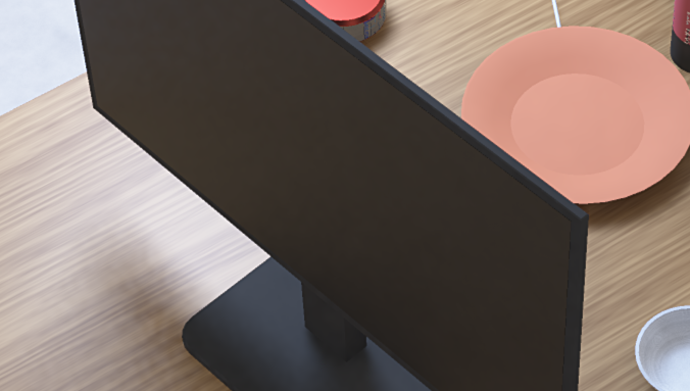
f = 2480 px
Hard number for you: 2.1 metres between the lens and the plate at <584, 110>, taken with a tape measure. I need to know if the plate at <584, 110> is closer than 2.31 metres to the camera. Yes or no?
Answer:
yes
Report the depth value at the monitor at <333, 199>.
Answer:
1.76 metres.
